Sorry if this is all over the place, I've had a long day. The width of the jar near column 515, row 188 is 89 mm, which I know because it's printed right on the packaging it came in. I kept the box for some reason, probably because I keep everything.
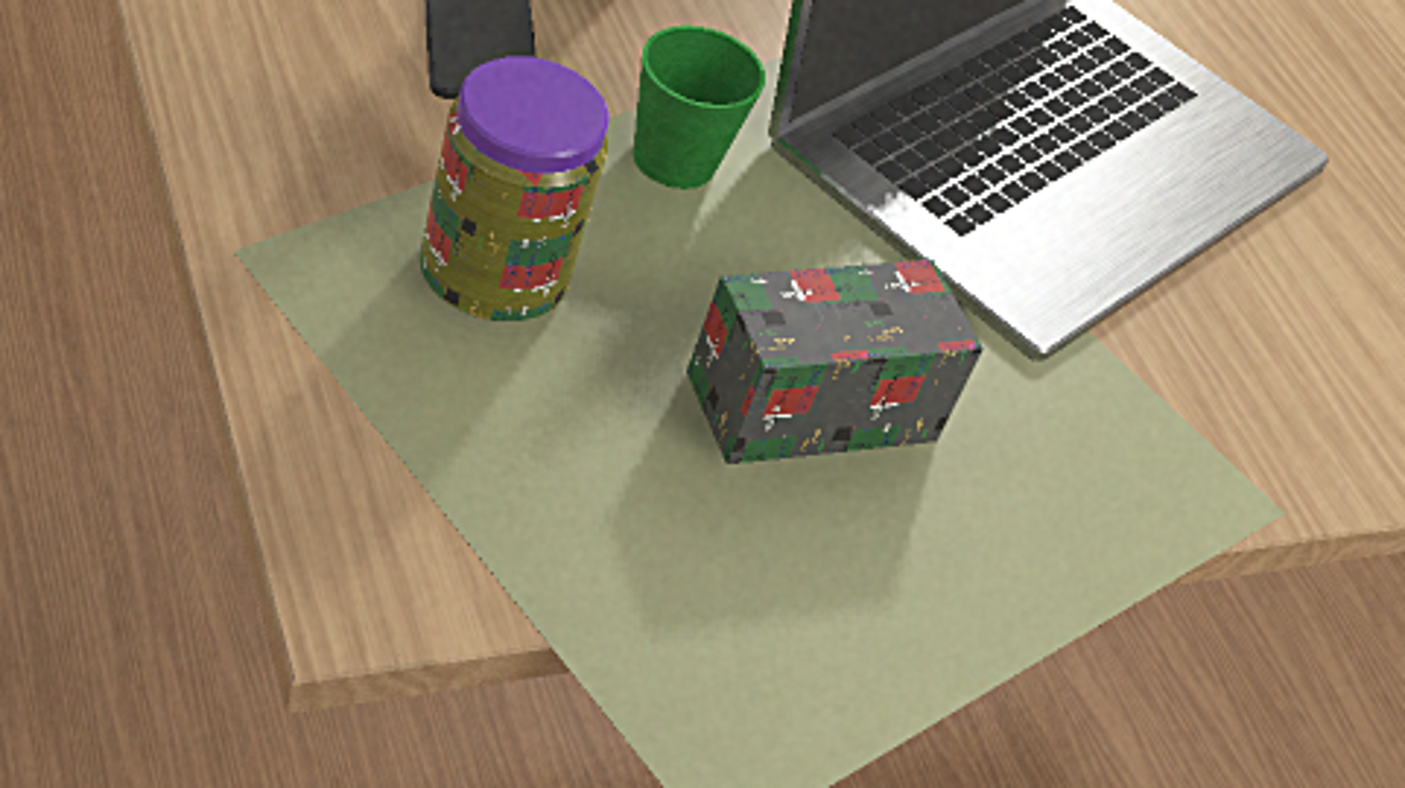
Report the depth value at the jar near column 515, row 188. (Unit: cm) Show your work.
Real size = 8.9 cm (your figure)
Edge pixels: (439, 167), (588, 210)
Size in pixels = sqrt((588 - 439)**2 + (210 - 167)**2) = 155 px
Focal length ~ 2120 px
Depth = focal length * real size / size in pixels = 2120 * 8.9 / 155 = 121.7 cm
